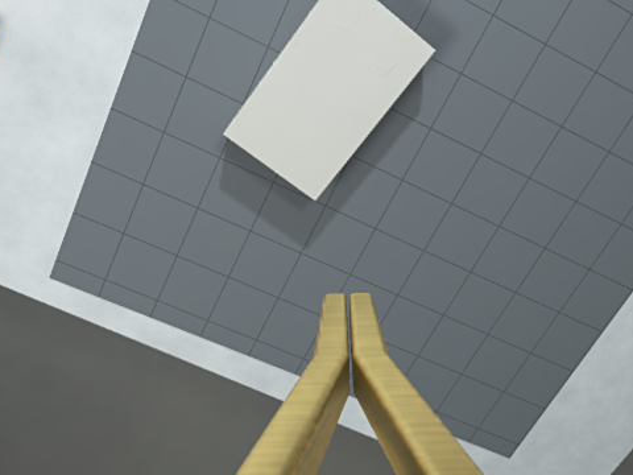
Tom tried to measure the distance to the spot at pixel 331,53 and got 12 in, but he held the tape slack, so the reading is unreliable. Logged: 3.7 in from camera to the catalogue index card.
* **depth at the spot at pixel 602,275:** 18.8 in
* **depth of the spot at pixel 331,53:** 14.8 in
